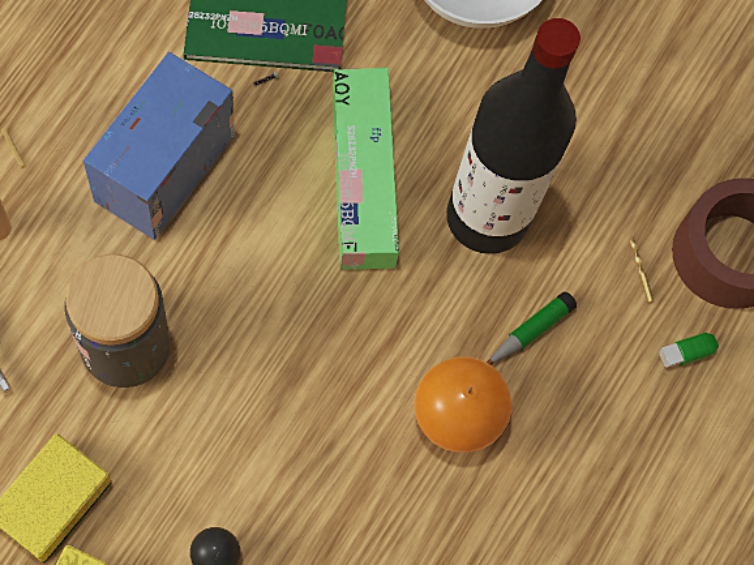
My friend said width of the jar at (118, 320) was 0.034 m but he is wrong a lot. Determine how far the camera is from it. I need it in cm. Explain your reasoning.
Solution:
Actual size: about 7.6 cm
Edge pixels: (73, 335), (164, 305)
Size in the image = sqrt((164 - 73)^2 + (335 - 305)^2) = 96 px
Focal length: about 1360 px
Distance from the camera = focal length * actual size / size in the image = 1360 * 7.6 / 96 = 107.7 cm
